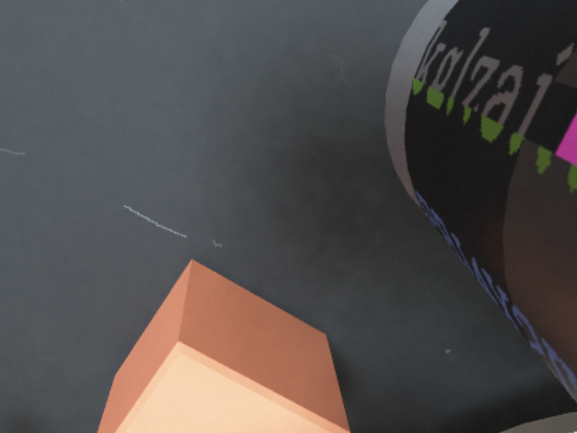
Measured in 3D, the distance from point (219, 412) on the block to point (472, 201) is 5.2 centimeters.
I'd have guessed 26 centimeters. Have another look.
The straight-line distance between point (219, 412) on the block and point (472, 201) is 5.2 centimeters.
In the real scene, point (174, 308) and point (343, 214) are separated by 3.8 centimeters, point to point.
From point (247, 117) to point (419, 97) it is 3.3 centimeters.
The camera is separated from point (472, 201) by 7.3 centimeters.
